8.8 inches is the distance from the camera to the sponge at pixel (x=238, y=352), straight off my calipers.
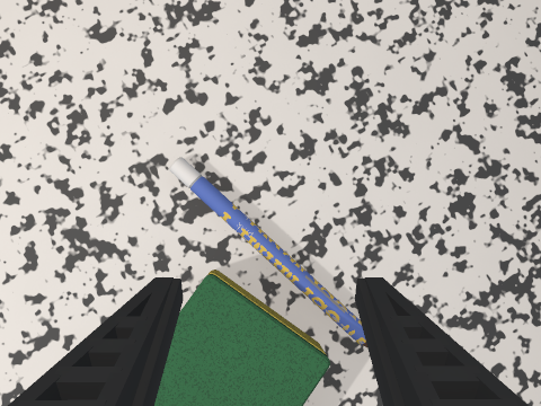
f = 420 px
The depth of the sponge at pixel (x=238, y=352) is 8.8 inches.
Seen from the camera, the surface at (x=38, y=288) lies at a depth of 10 inches.
